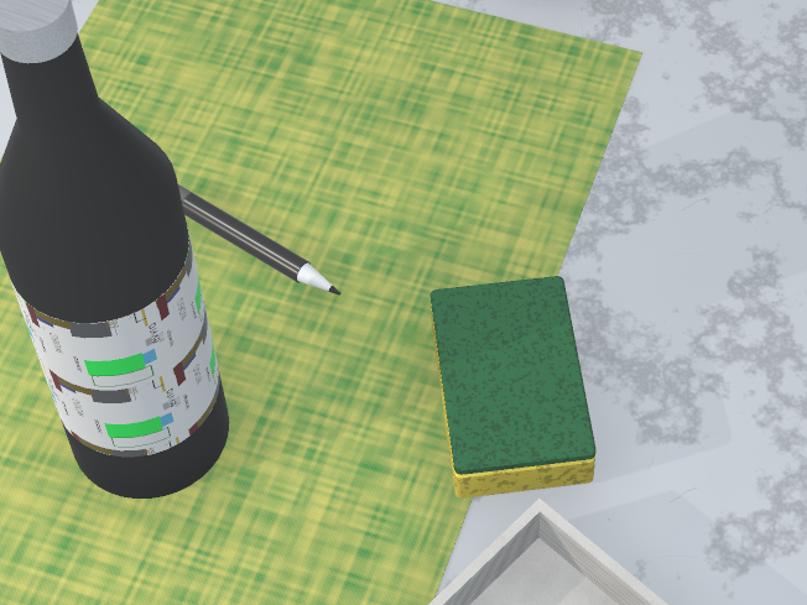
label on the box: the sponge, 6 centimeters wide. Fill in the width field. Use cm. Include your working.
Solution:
True size = 6.0 cm (given)
There's nothing to calculate: the width is 6.0 cm.
